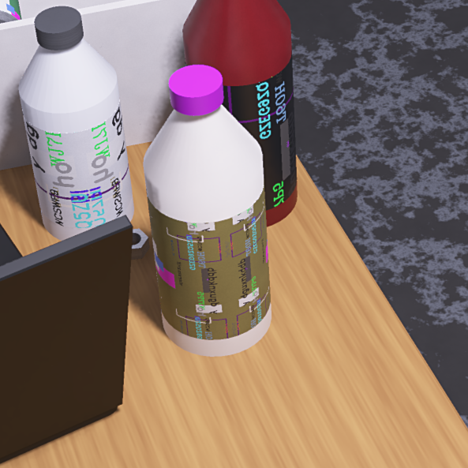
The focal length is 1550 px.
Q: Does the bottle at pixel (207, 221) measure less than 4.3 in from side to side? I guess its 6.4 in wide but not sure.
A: Yes
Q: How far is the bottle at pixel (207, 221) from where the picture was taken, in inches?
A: Around 35.1 in
